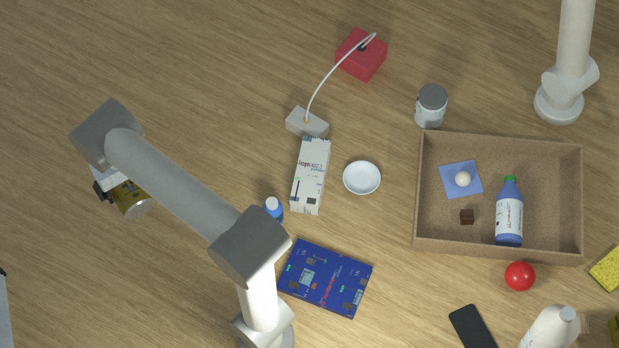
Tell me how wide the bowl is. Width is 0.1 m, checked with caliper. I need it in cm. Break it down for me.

Physical span ≈ 10.0 cm, as given
Answer: 10.0 cm
